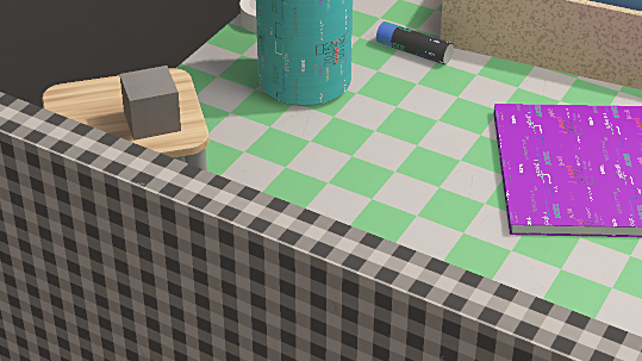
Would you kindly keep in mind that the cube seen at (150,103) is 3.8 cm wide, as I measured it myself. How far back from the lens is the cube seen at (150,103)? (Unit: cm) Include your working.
Actual size = 3.8 cm (as stated)
Opposite edges: (124, 107), (178, 97)
Size in pixels = sqrt((178 - 124)^2 + (107 - 97)^2) = 55 px
Focal length ≈ 1290 px
Distance from the camera = focal length * actual size / size in pixels = 1290 * 3.8 / 55 = 89.1 cm
